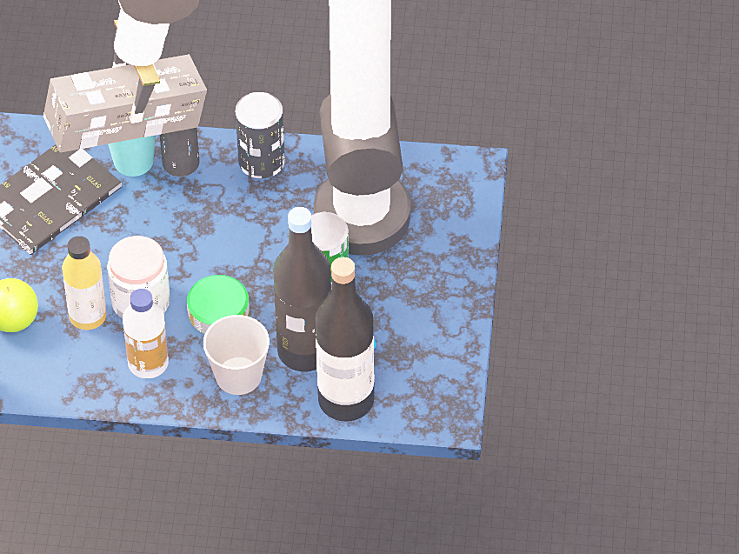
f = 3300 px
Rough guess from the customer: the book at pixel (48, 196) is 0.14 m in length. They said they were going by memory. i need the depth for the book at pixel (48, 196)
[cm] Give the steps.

Real size ≈ 17.2 cm
Edge pixels: (2, 229), (95, 160)
Apparent size = √((95 − 2)² + (229 − 160)²) = 116 px
Distance from the camera = focal length × real size ÷ apparent size = 3300 × 17.2 ÷ 116 = 489.3 cm
